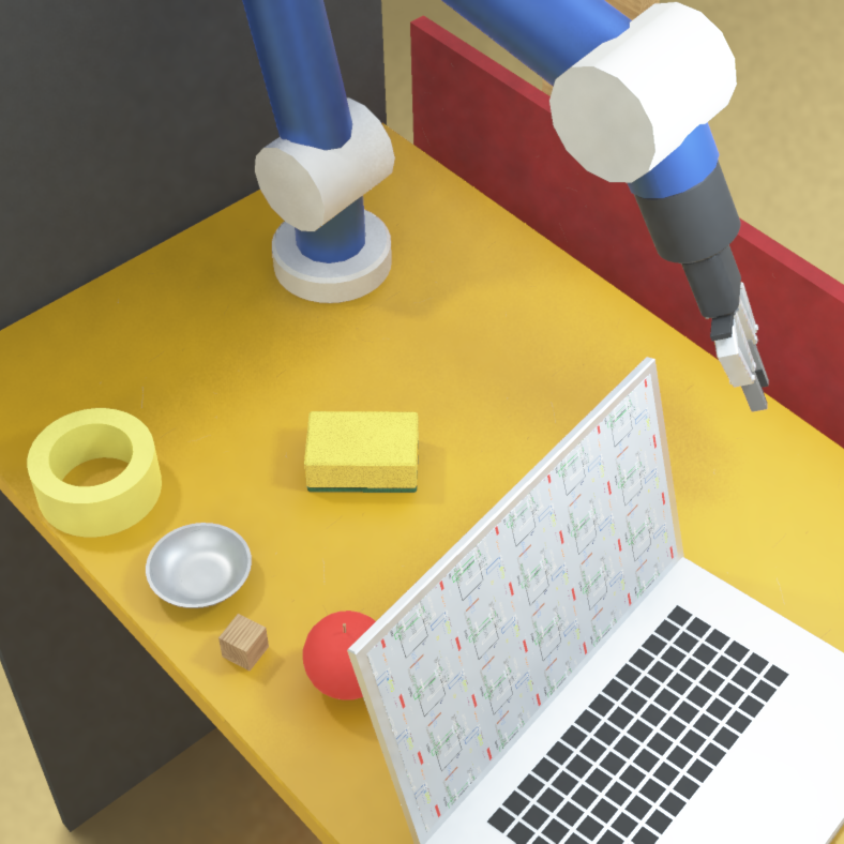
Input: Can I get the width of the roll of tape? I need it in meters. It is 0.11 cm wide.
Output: I think there's been a mix-up: it looks like 0.11 meters, not 0.11 cm.
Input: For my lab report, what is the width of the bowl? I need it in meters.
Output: Around 0.09 meters.
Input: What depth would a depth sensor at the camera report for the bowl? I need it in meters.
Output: Around 1.41 meters.
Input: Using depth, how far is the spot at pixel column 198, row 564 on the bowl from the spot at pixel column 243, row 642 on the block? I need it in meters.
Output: Around 0.11 meters.
